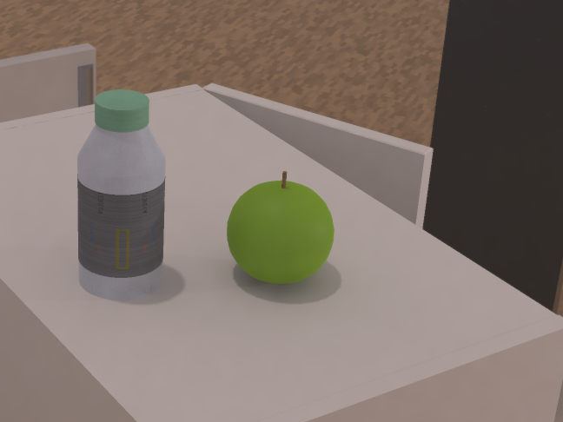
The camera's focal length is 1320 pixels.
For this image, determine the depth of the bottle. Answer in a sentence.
The camera sees the bottle at a depth of 73 cm.
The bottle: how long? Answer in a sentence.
Along its longest axis, the bottle measures 12.1 cm.
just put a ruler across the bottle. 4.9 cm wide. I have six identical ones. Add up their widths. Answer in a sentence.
It works out to 29.4 cm.
